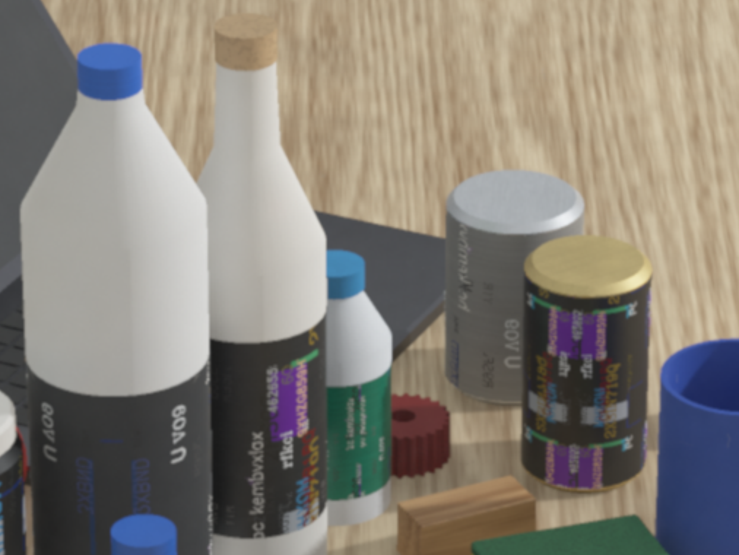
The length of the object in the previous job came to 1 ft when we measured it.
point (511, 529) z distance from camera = 8 ft
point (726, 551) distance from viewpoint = 8 ft
